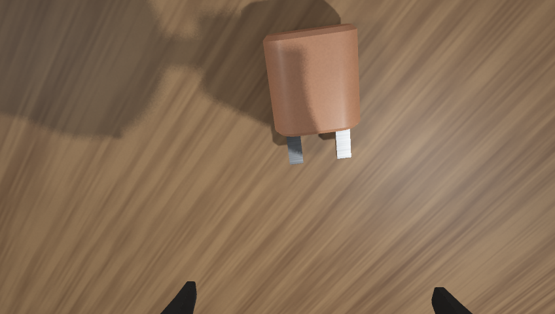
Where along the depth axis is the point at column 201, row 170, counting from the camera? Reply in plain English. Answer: Somewhere near 16.8 cm.
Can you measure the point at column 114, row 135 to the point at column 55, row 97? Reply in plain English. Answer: Roughly 3 cm in a straight line.
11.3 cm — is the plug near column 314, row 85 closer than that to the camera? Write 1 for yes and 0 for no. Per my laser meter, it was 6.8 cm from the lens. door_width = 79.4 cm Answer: 1
